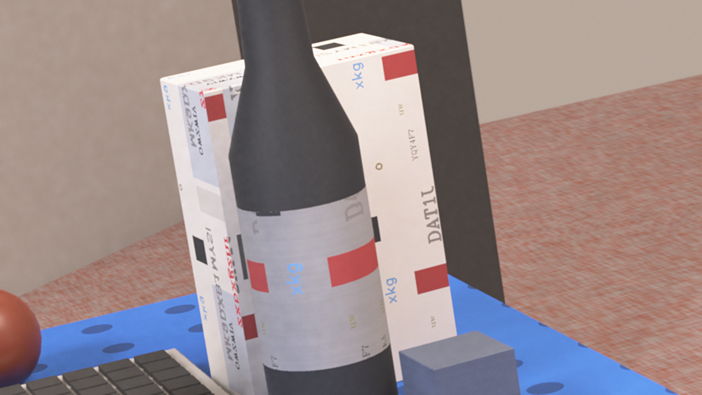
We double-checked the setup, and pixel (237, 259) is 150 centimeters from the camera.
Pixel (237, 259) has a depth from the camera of 150 centimeters.
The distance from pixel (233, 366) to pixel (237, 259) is 7.6 centimeters.
